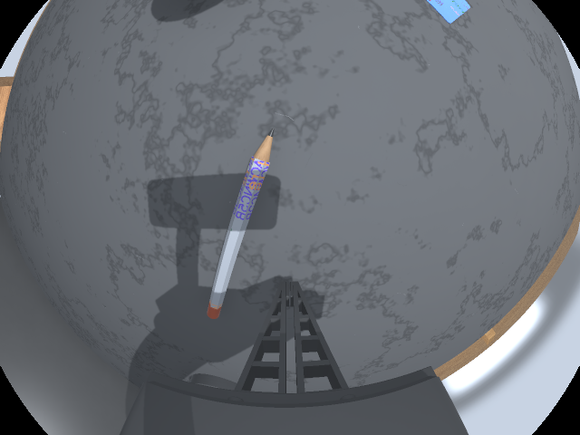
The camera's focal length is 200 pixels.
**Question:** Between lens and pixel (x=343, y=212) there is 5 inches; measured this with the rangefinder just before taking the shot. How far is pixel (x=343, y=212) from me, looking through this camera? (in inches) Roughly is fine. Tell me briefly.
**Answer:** In camera coordinates, pixel (x=343, y=212) has a depth of 5 inches.

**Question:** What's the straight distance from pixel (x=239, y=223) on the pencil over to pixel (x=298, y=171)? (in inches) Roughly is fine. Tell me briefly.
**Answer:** From pixel (x=239, y=223) on the pencil to pixel (x=298, y=171) it is 2 inches.

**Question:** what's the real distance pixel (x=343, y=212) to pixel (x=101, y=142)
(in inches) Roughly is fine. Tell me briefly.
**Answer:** The segment joining pixel (x=343, y=212) and pixel (x=101, y=142) has a length of 8 inches.

